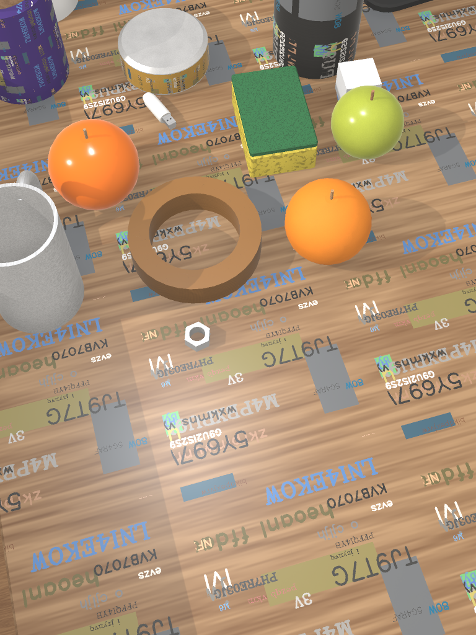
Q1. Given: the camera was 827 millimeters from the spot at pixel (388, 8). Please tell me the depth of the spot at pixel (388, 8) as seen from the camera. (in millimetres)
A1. 827 millimeters

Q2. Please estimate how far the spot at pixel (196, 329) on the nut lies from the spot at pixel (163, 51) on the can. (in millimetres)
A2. around 278 millimeters

